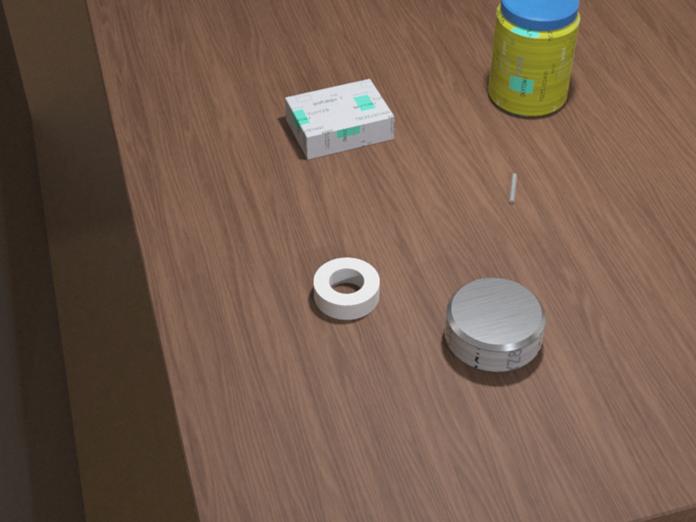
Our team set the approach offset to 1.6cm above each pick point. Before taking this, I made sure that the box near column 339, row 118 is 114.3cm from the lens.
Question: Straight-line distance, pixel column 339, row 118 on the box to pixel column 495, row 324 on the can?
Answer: 31.6cm

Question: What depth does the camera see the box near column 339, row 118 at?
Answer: 114.3cm

